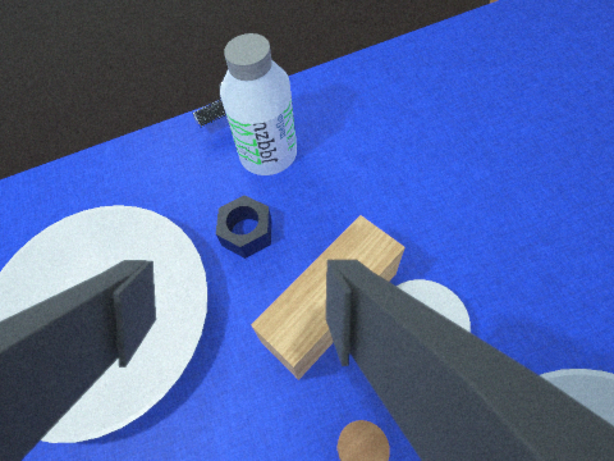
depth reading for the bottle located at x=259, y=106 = 29cm
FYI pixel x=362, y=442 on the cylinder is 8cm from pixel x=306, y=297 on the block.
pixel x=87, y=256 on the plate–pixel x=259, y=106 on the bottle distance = 17cm
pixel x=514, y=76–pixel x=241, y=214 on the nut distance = 26cm
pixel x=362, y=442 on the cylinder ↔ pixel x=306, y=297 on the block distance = 8cm
